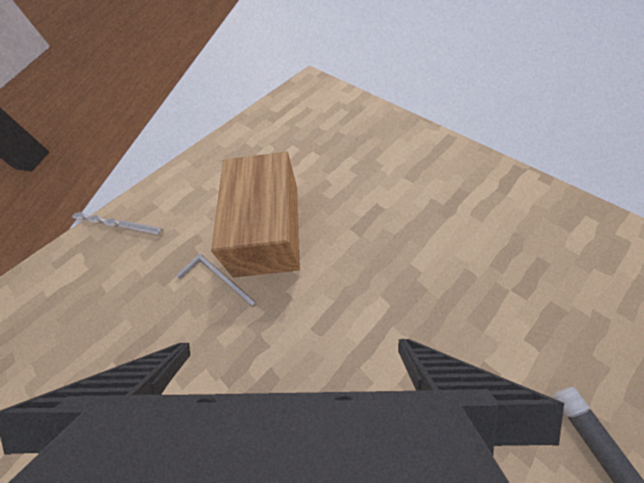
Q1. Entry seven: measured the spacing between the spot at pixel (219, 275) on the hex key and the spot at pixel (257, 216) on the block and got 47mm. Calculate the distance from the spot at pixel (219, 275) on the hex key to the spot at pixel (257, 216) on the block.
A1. 47mm.

